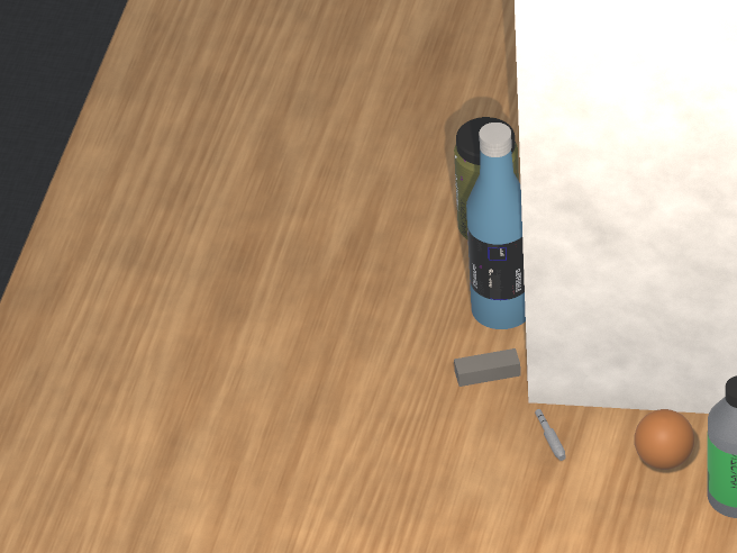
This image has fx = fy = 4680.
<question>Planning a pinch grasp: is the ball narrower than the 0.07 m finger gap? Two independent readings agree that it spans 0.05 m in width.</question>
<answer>yes</answer>
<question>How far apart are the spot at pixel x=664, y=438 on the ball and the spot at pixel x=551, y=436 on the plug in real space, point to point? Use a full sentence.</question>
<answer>The straight-line distance between the spot at pixel x=664, y=438 on the ball and the spot at pixel x=551, y=436 on the plug is 0.11 m.</answer>
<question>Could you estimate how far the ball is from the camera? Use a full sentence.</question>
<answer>Along the camera's viewing axis, the ball is 4 m out.</answer>
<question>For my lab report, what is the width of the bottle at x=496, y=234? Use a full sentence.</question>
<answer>The width across the bottle at x=496, y=234 works out to 0.05 m.</answer>
